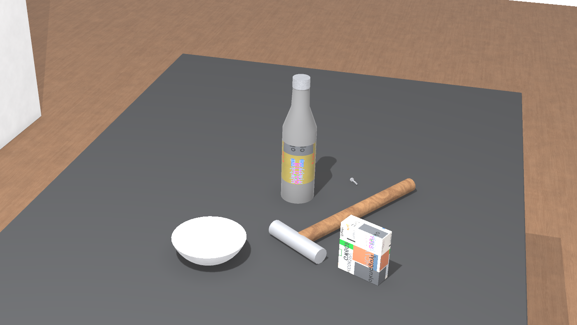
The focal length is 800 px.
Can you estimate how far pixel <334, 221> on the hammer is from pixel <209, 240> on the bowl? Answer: They're about 0.21 metres apart.
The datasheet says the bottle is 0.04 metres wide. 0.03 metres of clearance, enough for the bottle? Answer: no
